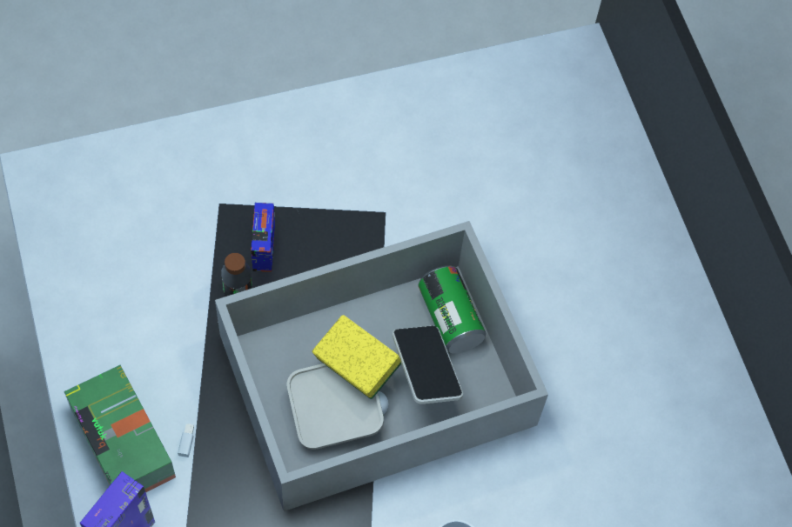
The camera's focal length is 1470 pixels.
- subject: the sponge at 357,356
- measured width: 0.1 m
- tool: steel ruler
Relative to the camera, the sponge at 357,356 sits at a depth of 2.9 m.
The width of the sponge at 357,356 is 0.1 m.
